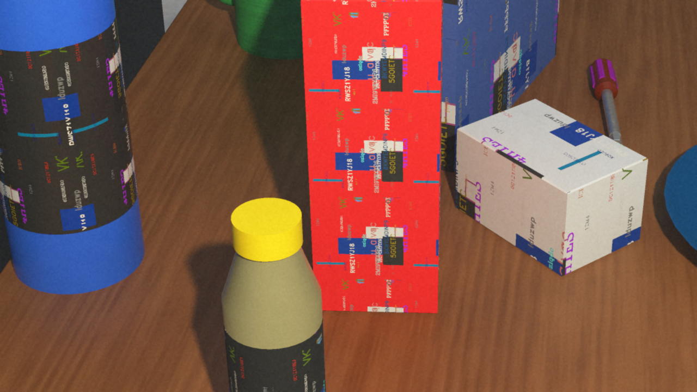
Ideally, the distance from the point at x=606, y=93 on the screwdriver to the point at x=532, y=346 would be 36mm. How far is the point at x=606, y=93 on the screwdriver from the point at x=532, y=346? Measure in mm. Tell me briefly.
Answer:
Straight line: 274mm.
